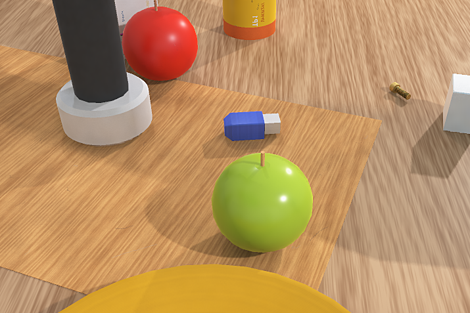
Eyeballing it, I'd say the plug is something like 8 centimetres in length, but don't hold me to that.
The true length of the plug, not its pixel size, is 5 centimetres.
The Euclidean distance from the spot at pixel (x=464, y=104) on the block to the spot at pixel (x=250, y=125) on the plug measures 18 centimetres.
